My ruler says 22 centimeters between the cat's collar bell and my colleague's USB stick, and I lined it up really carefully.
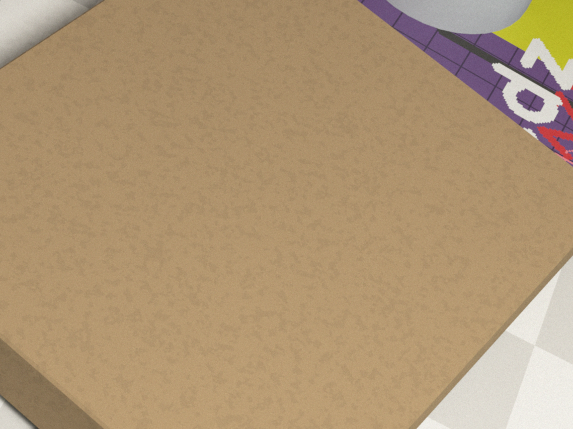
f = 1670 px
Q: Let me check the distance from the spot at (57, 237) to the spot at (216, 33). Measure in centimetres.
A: 9.9 cm
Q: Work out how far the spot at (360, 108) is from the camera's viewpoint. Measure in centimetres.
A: 51.7 cm
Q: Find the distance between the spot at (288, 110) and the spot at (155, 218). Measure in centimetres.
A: 6.4 cm
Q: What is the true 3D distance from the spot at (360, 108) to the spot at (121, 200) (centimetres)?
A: 9 cm
